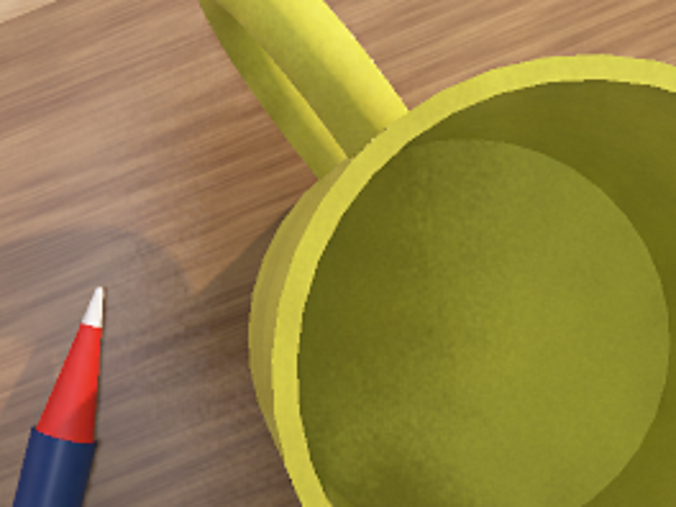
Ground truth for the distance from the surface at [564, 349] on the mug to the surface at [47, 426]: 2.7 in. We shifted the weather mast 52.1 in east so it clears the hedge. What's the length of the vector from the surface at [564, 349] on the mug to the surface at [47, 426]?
2.7 in
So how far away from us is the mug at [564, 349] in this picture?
7.2 in
